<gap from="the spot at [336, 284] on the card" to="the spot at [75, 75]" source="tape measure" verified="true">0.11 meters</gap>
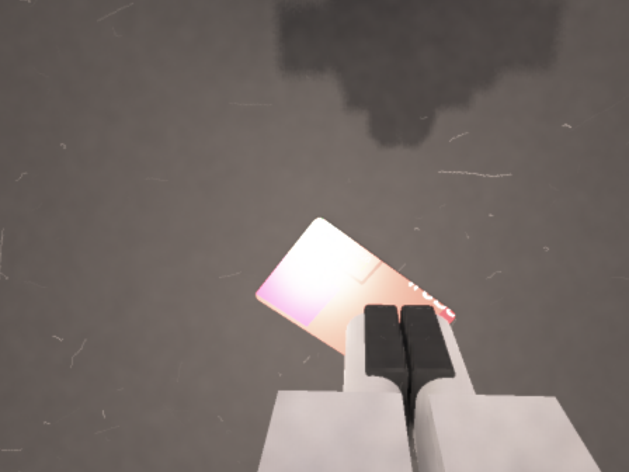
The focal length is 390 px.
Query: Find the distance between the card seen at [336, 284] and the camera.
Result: Around 0.146 meters
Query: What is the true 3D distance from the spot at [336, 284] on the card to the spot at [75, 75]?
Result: 0.11 meters
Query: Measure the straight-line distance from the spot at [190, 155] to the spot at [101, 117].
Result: Around 0.03 meters
